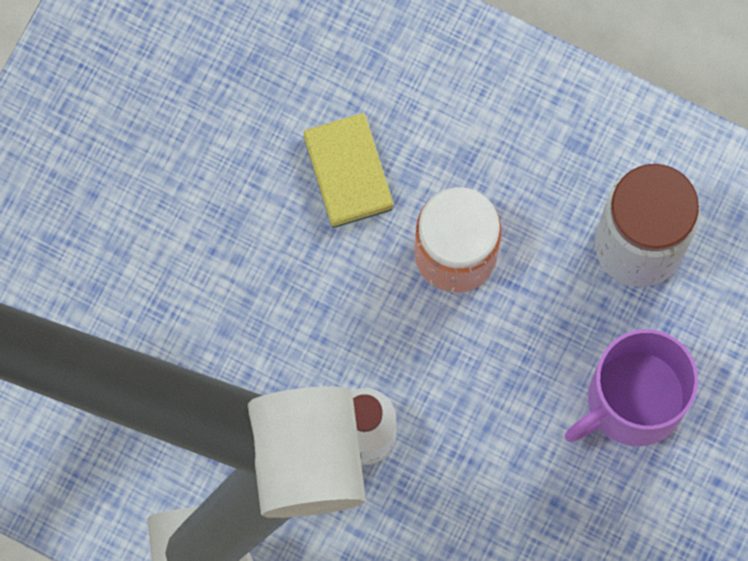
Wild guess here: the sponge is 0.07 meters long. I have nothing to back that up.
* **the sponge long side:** 0.09 meters.
